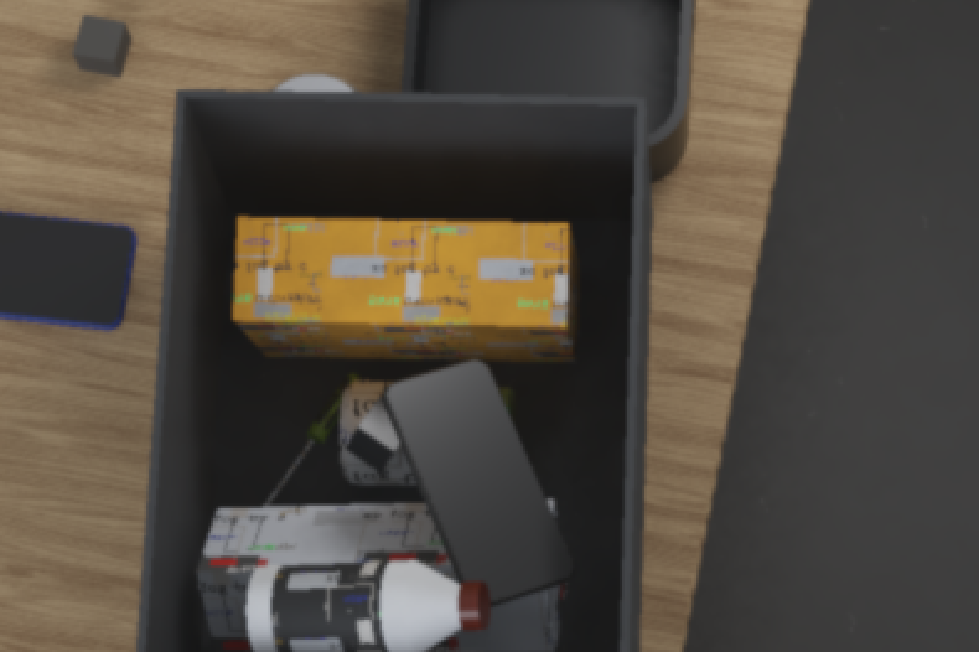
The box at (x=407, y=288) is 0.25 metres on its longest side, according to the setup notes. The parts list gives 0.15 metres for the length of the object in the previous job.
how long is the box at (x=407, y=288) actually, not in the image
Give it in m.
0.25 metres
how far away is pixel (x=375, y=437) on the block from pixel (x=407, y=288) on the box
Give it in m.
0.11 metres
